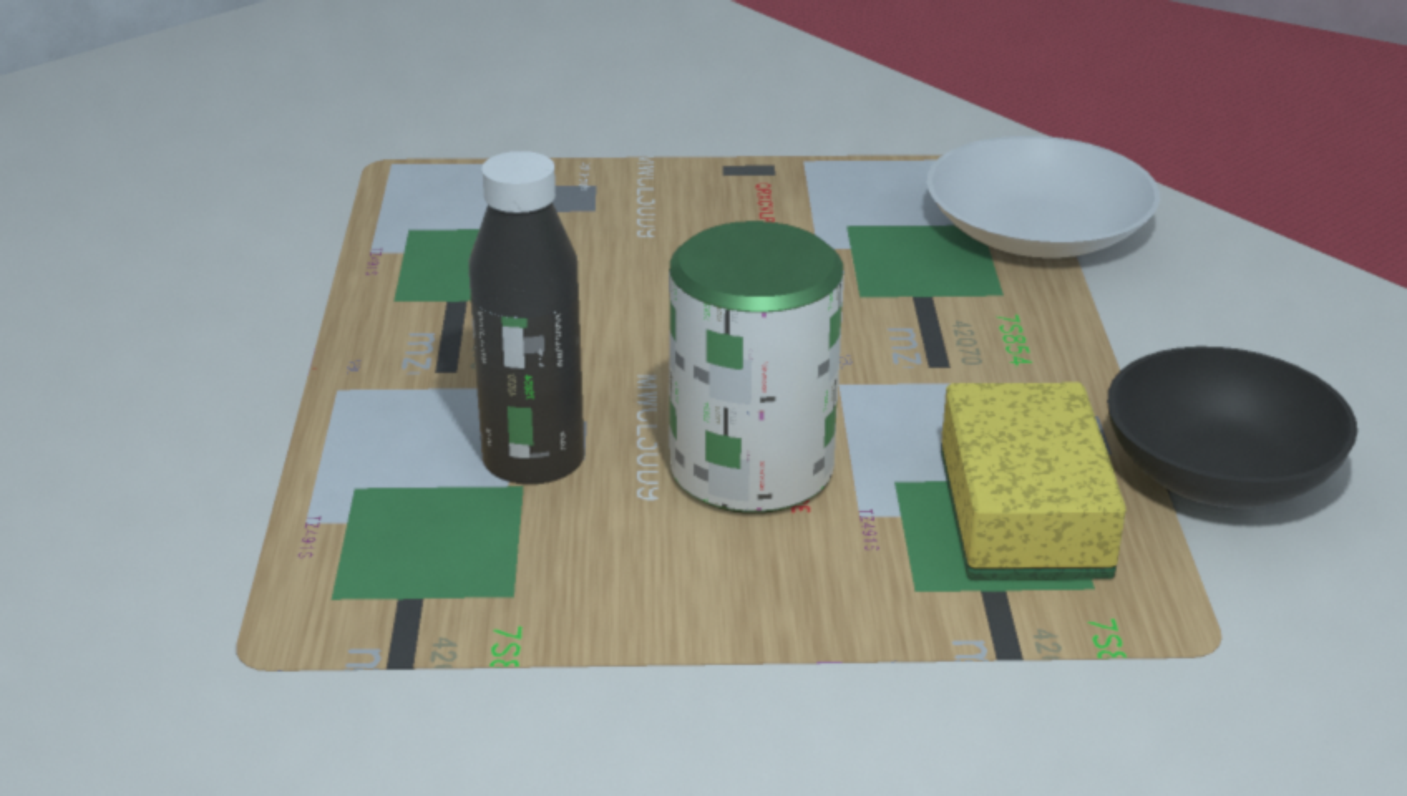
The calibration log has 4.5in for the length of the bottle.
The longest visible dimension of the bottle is 4.5in.
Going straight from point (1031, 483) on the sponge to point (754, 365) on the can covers 3.7in.
